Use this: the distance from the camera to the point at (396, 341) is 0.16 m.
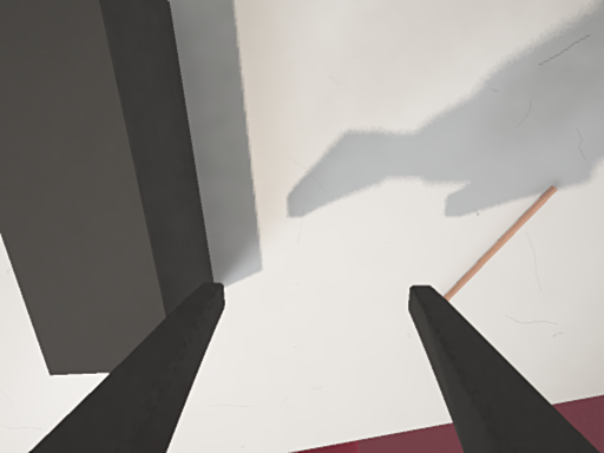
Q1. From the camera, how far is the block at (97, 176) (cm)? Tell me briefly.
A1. It's 9.2 cm away.

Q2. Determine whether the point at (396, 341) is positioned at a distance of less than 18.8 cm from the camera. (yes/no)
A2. Yes.

